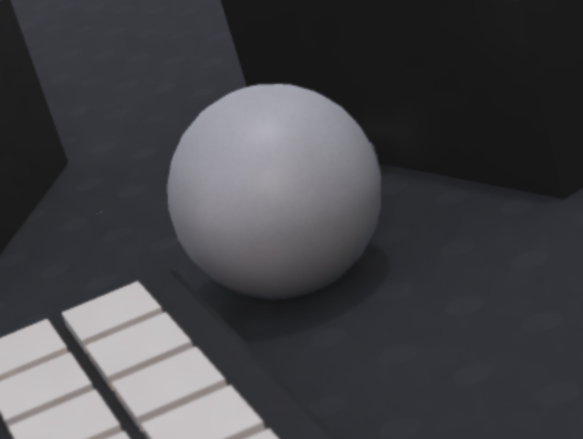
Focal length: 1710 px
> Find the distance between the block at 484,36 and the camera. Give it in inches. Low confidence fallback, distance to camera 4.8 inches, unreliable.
The camera is separated from the block at 484,36 by 13.7 inches.
